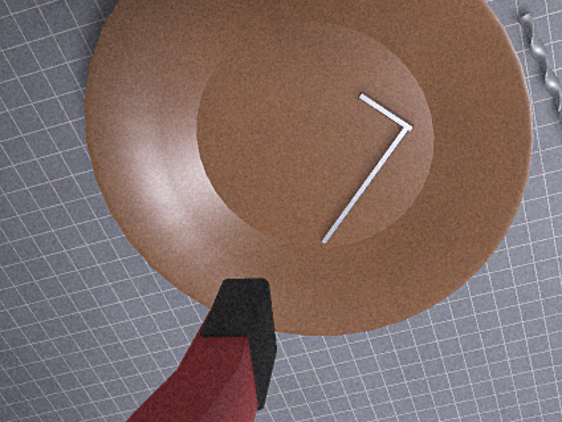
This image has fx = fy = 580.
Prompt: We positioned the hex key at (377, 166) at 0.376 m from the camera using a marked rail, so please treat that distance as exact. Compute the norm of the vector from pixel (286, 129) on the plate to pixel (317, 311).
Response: approx. 0.132 m

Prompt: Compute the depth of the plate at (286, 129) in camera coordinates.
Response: approx. 0.38 m

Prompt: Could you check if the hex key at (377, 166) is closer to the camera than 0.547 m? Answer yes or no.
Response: yes

